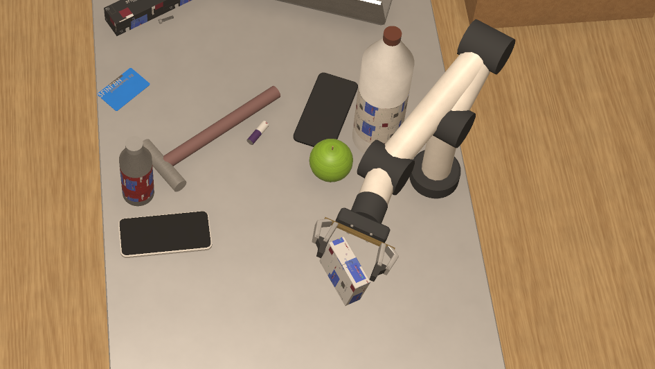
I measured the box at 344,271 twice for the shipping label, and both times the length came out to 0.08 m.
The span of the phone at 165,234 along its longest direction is 0.13 m.
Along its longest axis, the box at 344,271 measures 0.08 m.
